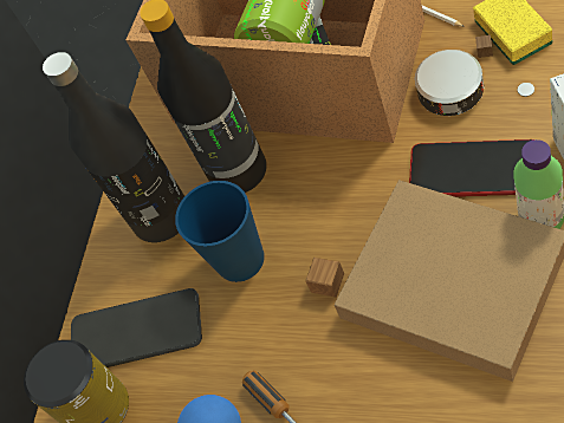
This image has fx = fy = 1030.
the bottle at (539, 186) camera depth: 107.5 cm.
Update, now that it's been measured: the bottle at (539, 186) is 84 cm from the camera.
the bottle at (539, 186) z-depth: 84 cm.
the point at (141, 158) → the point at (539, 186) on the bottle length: 34.3 cm.
